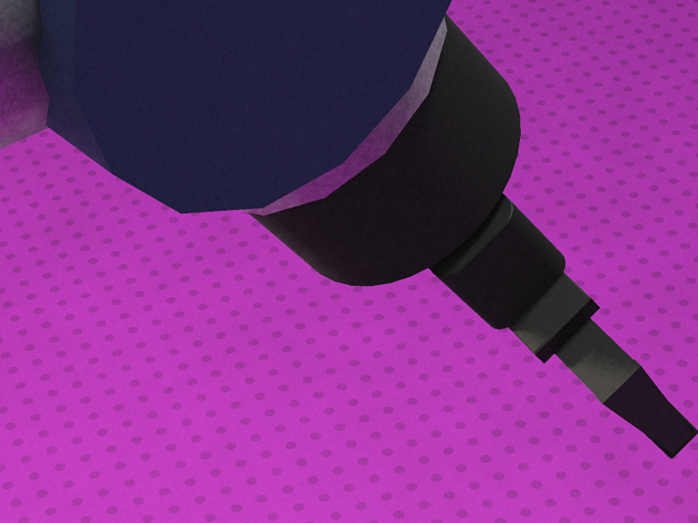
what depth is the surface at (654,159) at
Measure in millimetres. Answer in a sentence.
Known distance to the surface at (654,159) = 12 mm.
That 12 mm doesn't fit this picture. I'd estimate 1240 mm.
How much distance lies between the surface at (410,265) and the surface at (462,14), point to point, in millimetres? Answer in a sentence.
They're about 963 mm apart.
